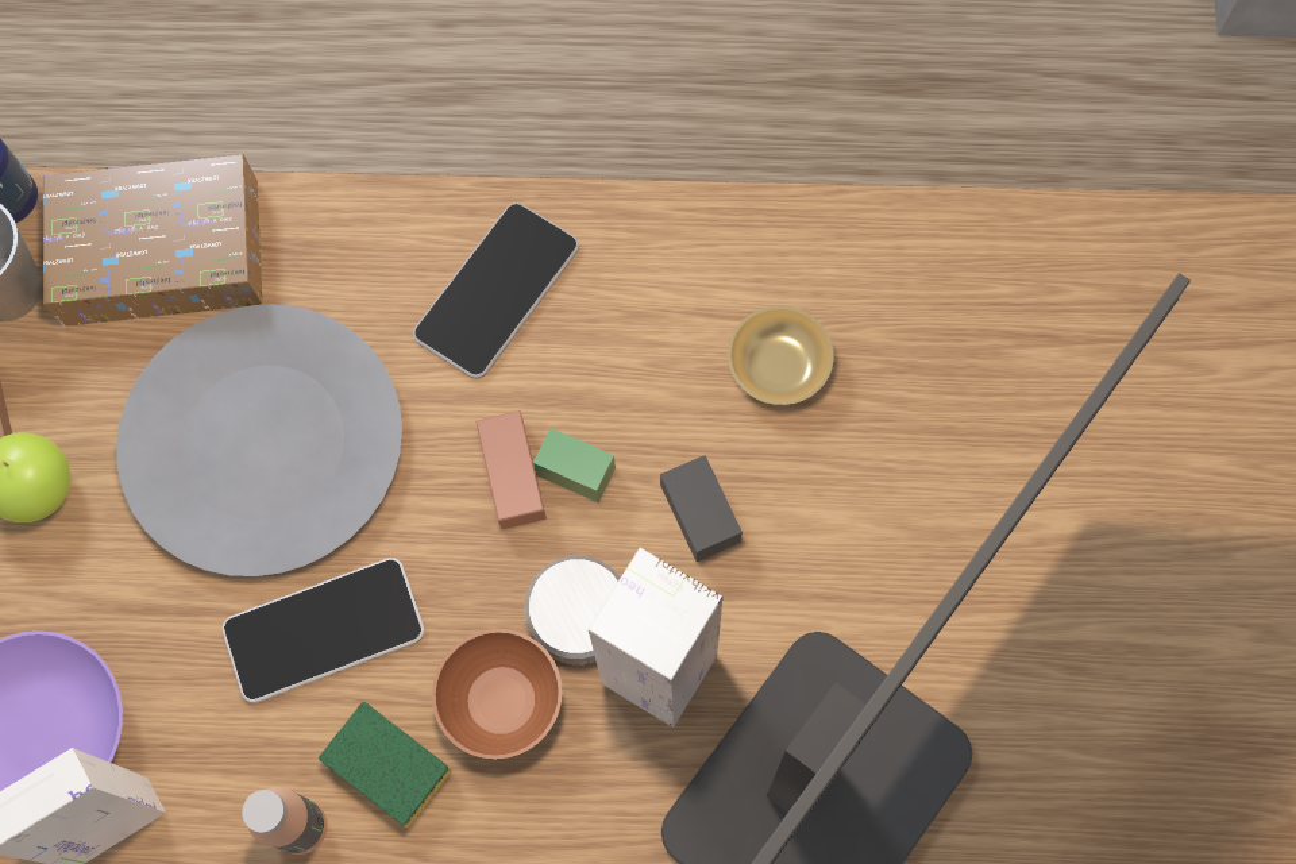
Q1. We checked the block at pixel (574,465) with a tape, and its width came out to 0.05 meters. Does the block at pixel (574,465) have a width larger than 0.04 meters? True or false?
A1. True

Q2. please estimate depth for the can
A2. 1.65 meters

